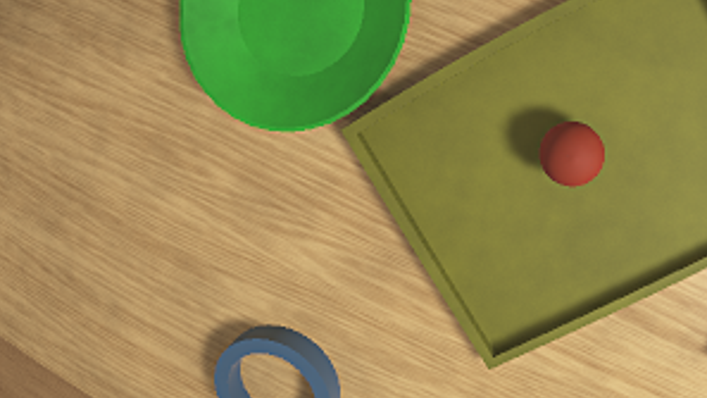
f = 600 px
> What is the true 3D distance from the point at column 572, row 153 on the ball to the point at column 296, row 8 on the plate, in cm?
20.3 cm
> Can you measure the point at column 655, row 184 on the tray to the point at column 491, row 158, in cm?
10.8 cm
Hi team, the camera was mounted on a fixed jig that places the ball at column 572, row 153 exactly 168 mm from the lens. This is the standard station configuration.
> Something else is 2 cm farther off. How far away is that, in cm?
18.8 cm
